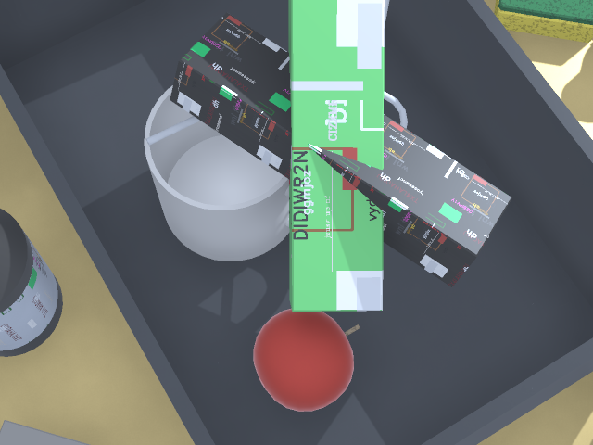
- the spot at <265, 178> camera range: 66.1 cm
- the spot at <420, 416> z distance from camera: 60.9 cm
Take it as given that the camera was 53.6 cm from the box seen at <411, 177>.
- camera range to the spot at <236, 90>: 53.7 cm
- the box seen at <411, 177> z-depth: 53.6 cm
